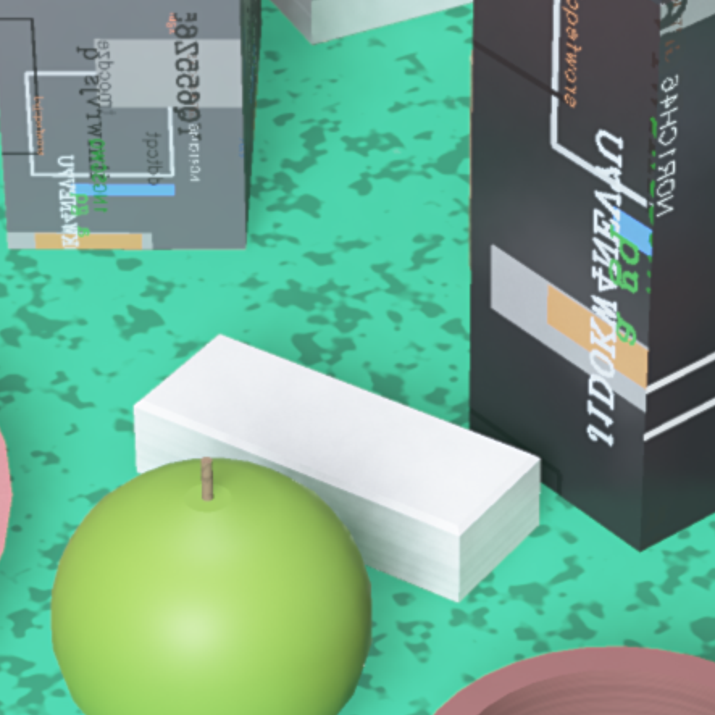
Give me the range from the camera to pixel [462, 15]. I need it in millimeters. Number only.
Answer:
1229
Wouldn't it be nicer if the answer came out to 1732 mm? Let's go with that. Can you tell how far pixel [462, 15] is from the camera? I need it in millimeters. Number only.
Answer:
1229
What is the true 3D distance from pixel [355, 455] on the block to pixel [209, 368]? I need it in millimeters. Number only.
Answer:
50
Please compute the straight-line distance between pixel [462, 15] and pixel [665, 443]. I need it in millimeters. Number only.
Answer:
246
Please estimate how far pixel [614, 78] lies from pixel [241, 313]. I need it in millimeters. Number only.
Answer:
176
